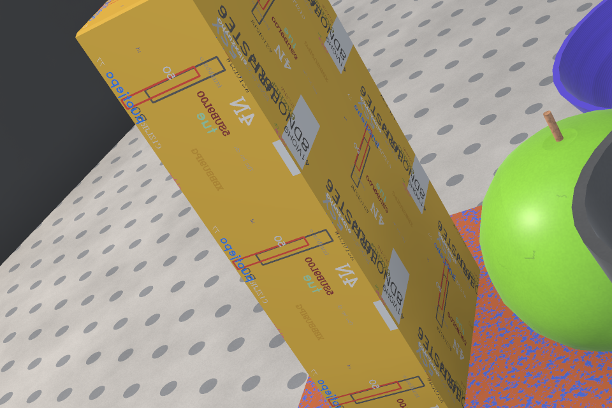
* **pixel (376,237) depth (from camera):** 33.3 cm.
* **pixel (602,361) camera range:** 33.7 cm.
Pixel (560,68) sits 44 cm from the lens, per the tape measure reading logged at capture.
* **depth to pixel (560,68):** 44 cm.
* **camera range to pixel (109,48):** 28.6 cm.
